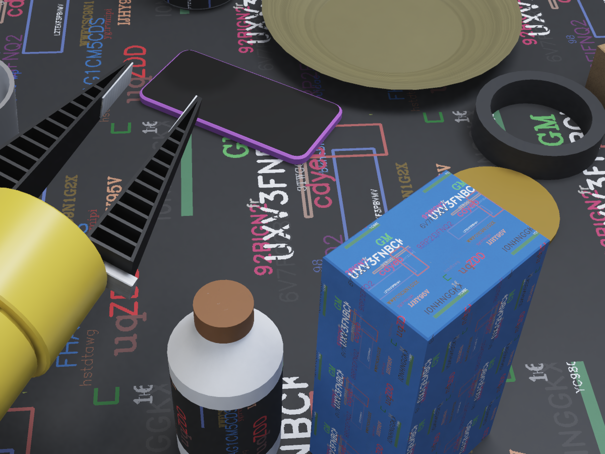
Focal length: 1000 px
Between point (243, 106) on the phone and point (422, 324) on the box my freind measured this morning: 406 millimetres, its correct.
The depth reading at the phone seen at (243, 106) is 823 millimetres.
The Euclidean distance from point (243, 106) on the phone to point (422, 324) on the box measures 406 millimetres.
